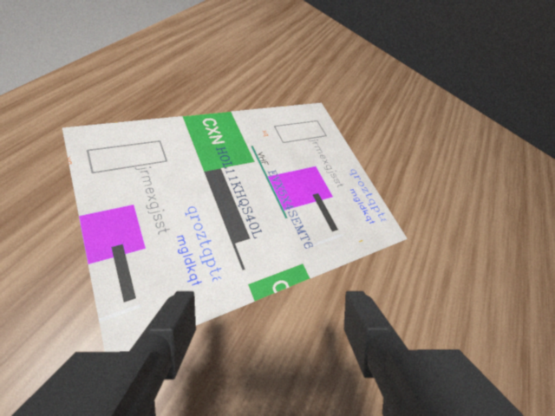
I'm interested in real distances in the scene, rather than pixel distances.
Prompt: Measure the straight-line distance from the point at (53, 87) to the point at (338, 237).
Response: 32.1 cm.

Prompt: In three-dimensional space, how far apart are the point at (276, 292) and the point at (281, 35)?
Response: 39.3 cm.

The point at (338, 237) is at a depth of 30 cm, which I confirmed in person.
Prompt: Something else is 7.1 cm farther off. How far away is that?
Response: 37.1 cm.

